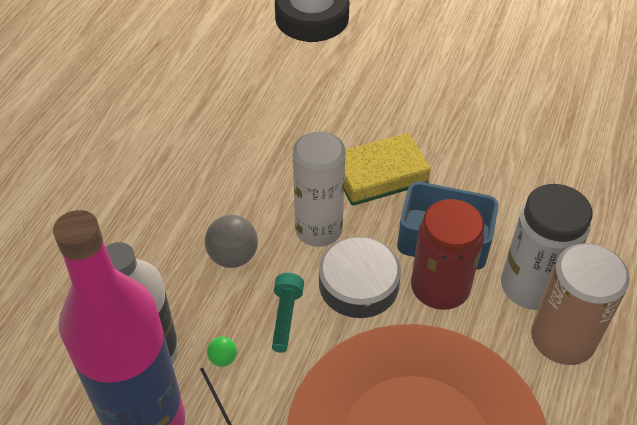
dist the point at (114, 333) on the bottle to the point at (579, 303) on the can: 41 cm
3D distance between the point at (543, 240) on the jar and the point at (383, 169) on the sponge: 23 cm
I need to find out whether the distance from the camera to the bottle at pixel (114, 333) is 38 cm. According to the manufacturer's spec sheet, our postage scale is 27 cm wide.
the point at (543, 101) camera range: 108 cm
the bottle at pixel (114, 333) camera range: 63 cm
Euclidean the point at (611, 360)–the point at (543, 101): 37 cm
